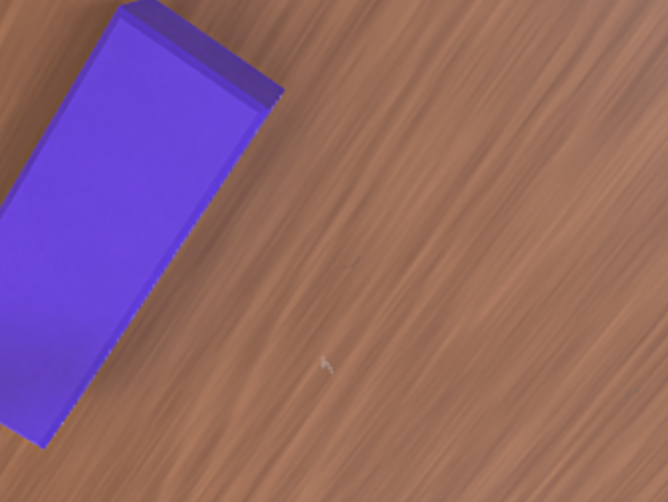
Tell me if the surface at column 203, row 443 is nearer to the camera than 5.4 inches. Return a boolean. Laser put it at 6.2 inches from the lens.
False
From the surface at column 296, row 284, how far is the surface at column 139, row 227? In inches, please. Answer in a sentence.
I get 1.1 inches.
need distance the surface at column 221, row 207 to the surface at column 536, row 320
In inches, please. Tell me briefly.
Straight line: 1.9 inches.
